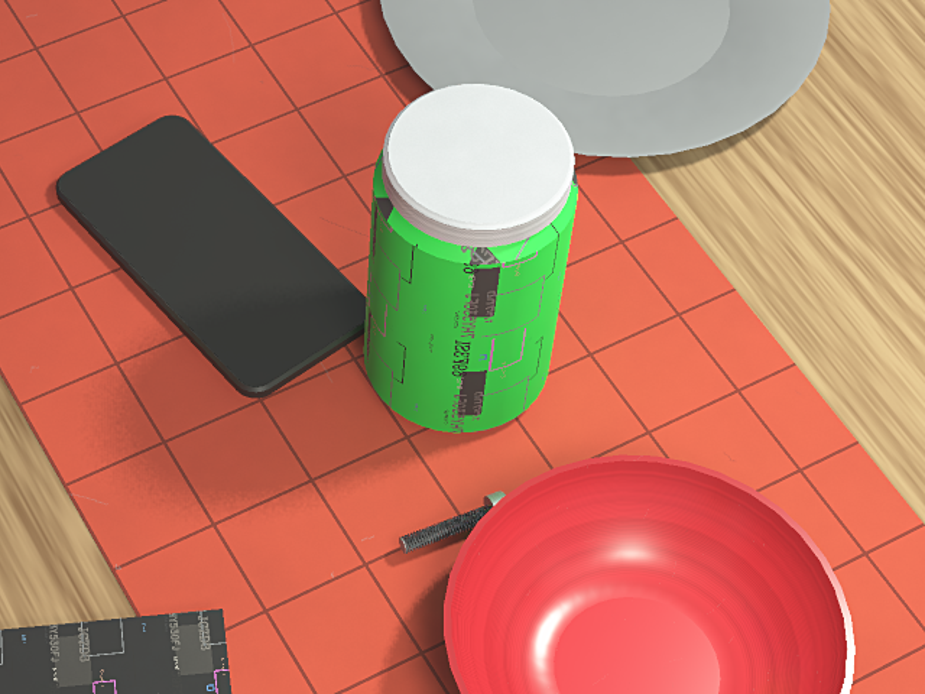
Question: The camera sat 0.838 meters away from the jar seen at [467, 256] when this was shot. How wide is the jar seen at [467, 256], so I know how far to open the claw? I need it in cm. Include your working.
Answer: Depth ≈ 83.8 cm, as given
Opposite edges: (369, 251), (565, 265)
Span in pixels = √((565 - 369)² + (265 - 251)²) = 196 px
Focal length ≈ 2340 px
Real span = depth × span in pixels / focal length = 83.8 × 196 / 2340 = 7.0 cm
